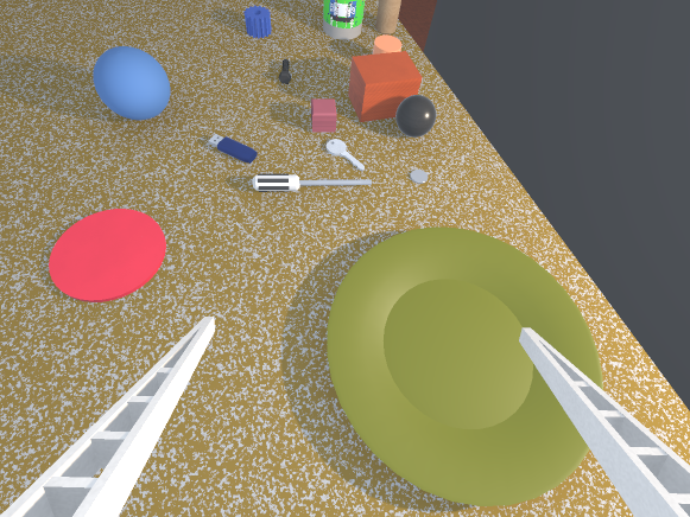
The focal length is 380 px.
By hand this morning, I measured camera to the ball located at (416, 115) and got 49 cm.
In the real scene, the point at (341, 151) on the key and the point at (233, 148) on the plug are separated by 14 cm, point to point.
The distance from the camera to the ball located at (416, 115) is 49 cm.
